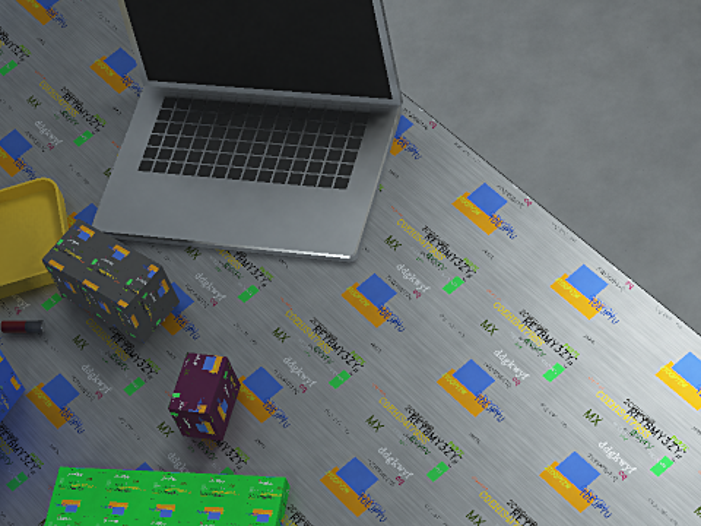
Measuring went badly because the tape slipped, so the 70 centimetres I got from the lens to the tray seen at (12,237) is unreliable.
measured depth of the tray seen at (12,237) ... 282 centimetres
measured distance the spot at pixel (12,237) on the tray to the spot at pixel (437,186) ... 51 centimetres
